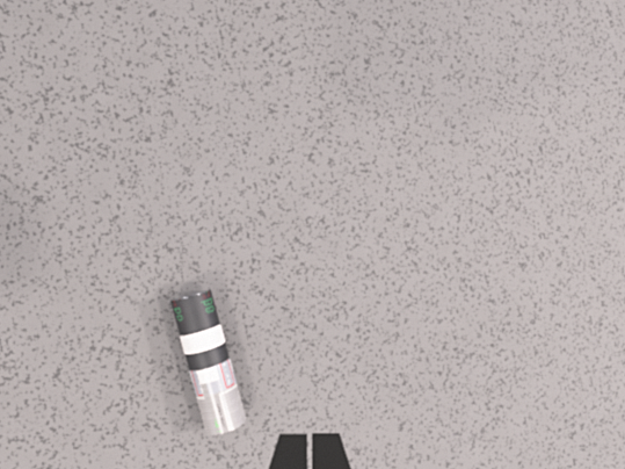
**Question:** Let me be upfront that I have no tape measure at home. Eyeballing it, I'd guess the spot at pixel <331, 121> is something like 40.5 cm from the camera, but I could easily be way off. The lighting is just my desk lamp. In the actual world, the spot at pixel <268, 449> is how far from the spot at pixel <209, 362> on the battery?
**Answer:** 6.5 cm

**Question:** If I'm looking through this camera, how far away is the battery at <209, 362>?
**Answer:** 26.2 cm

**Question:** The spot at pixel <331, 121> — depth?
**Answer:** 30.5 cm

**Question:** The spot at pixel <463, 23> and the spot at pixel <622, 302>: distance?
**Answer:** 20.6 cm

